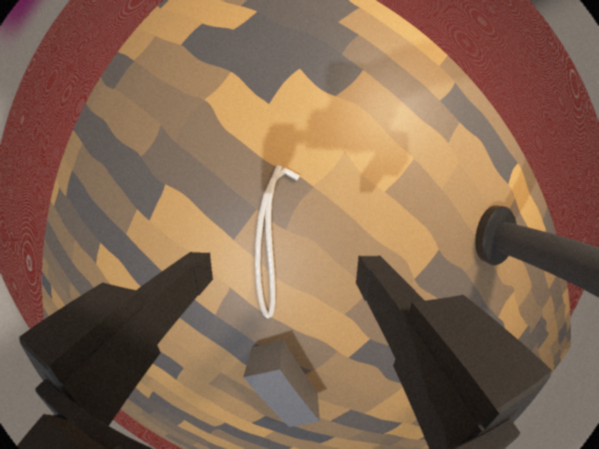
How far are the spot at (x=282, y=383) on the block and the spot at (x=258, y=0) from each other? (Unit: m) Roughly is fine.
0.51m

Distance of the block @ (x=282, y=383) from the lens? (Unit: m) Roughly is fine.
0.22m

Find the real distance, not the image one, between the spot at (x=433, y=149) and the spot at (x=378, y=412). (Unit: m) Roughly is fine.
0.47m

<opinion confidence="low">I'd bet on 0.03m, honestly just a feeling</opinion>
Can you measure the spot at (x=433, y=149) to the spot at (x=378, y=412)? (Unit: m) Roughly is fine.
0.47m

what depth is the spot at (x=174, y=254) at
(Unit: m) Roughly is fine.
0.26m

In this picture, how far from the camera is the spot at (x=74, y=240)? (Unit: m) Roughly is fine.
0.25m

